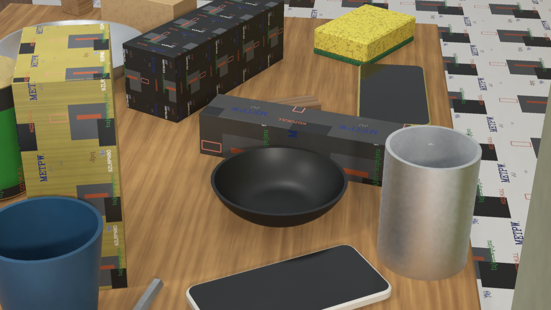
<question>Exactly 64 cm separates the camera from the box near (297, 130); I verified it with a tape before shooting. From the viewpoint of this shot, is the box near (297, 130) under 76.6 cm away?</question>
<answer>Yes</answer>
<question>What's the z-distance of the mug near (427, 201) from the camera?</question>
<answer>51.6 cm</answer>
